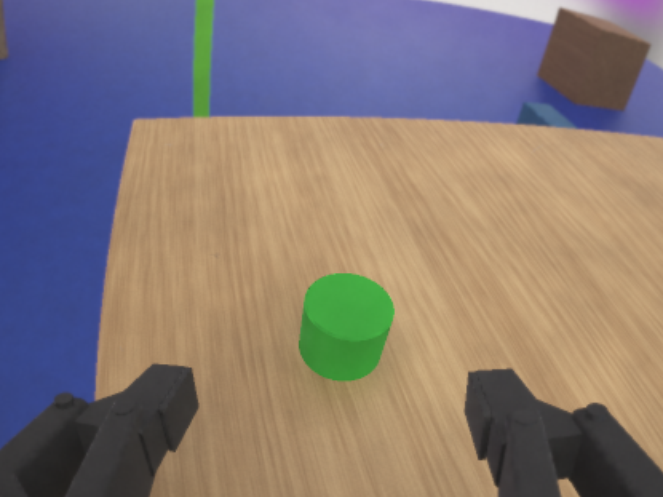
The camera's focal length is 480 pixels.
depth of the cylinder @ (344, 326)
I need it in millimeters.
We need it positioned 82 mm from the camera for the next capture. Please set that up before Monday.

Roughly 151 mm.

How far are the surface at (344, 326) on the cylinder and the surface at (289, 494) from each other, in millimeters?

Around 55 mm, point to point.

